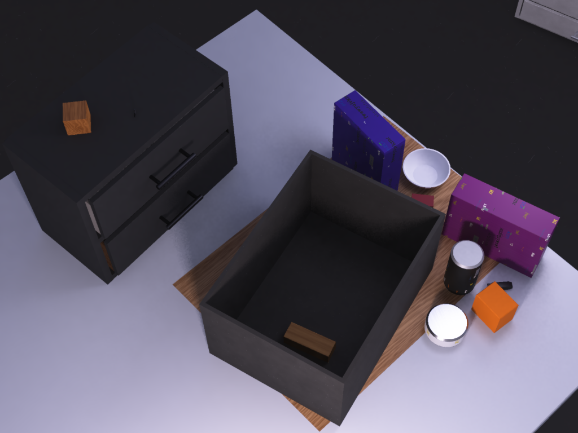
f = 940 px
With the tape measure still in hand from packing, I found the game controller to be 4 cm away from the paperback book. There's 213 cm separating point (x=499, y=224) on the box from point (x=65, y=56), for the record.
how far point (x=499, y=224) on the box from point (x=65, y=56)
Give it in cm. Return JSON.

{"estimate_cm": 213}

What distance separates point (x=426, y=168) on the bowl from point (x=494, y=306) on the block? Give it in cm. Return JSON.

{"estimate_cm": 40}

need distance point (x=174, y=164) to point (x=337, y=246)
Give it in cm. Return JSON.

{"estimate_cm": 40}

